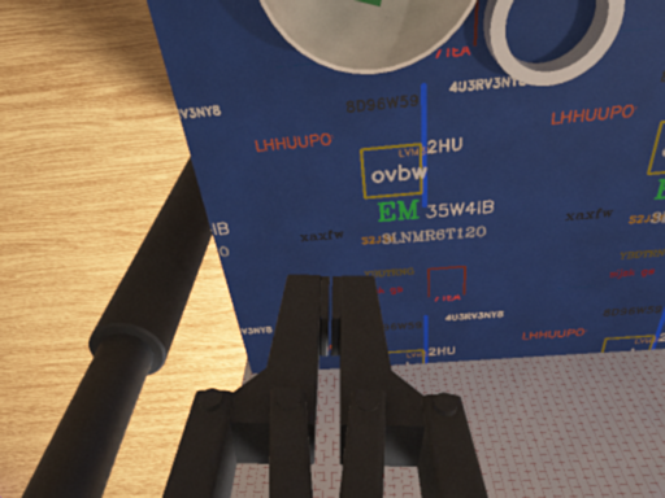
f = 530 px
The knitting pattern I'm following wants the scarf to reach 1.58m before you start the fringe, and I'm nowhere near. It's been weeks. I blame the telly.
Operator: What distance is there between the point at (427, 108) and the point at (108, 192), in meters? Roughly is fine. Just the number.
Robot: 1.05
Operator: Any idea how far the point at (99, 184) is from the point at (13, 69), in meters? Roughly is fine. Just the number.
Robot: 0.3
